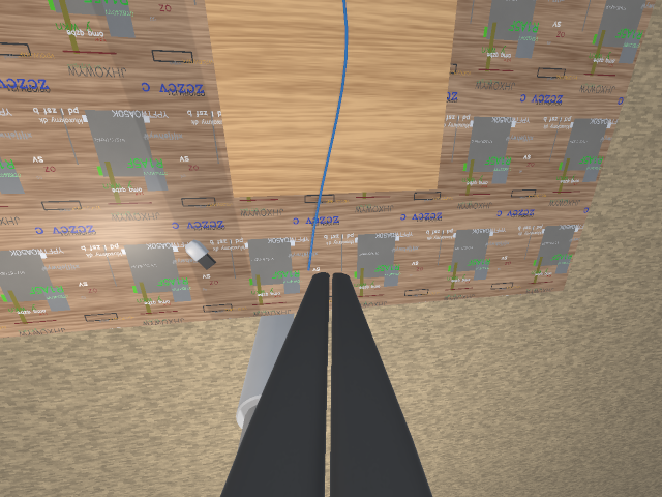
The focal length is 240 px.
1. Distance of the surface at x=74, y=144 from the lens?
Maybe 26.7 cm.
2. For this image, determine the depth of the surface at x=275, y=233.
32.7 cm.
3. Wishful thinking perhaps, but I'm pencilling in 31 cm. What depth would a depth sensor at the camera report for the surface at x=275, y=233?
Its depth is about 32.7 cm.
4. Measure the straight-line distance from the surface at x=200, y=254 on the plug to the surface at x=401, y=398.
Approximately 155.9 cm.
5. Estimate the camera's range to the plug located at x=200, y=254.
I'd say 30.9 cm.
